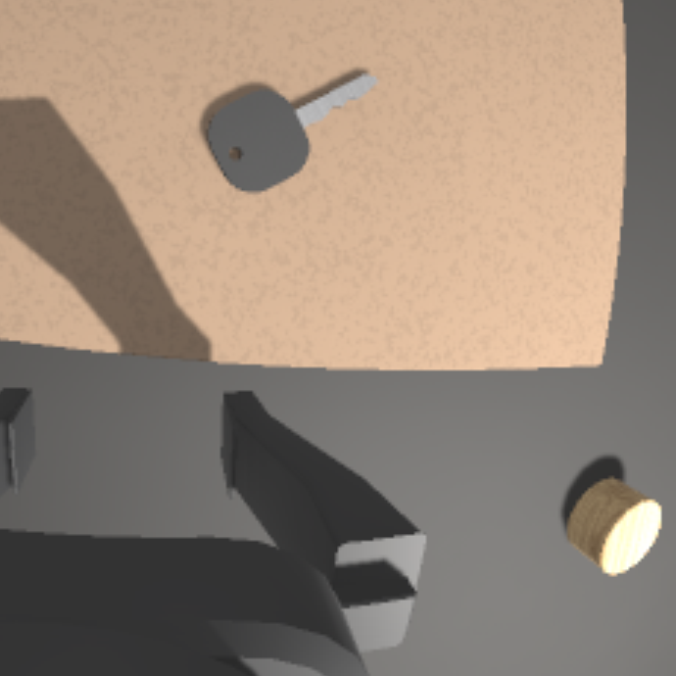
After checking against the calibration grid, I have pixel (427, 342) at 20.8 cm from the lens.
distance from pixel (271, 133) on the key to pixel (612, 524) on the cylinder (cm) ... 23.6
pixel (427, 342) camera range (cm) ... 20.8
